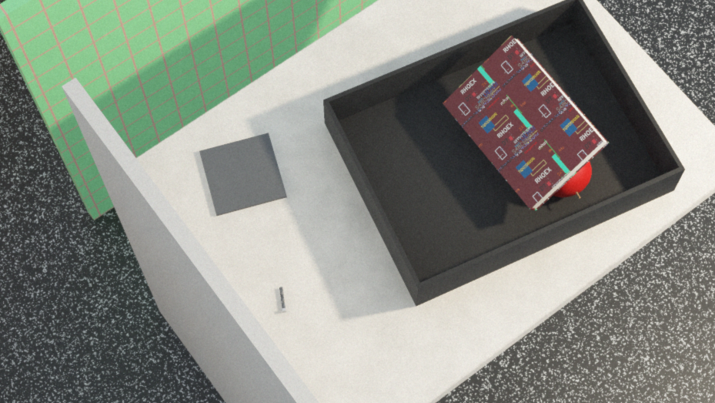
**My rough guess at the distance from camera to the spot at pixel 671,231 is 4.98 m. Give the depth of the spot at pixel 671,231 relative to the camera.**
The spot at pixel 671,231 sits 2.61 m from the camera.

